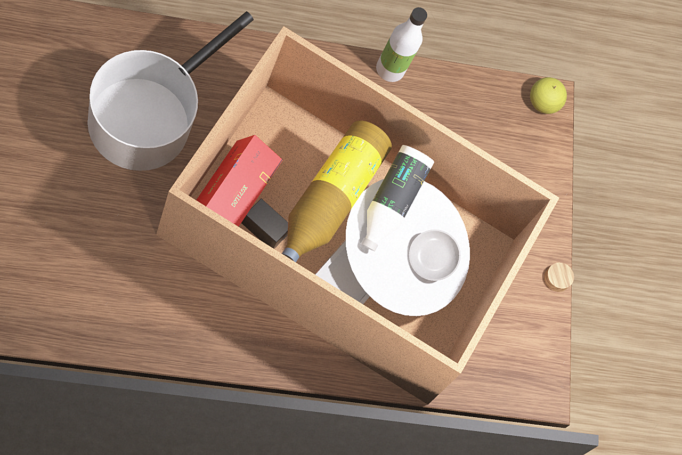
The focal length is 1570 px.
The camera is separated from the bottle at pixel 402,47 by 3.02 m.
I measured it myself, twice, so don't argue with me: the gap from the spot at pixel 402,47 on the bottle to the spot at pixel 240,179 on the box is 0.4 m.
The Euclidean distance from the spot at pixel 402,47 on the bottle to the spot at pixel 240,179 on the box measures 0.4 m.
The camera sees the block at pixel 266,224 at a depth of 2.84 m.
